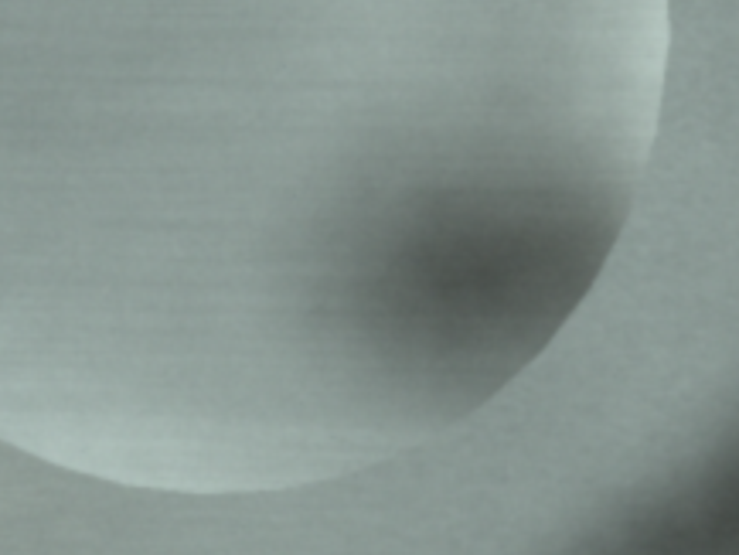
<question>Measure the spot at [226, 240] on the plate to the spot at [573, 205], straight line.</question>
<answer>1.7 inches</answer>
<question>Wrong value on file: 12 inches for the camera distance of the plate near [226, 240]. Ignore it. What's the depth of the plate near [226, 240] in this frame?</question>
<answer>6.6 inches</answer>
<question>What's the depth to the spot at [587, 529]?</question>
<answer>6.4 inches</answer>
